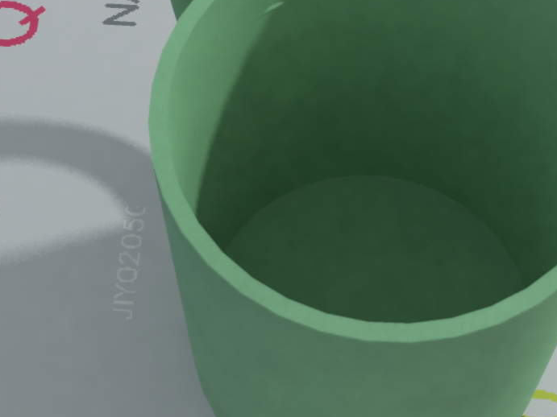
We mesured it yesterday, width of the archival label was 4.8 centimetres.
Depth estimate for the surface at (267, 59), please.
About 27.4 centimetres
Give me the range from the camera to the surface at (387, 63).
About 28.8 centimetres
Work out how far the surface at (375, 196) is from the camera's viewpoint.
About 33.2 centimetres
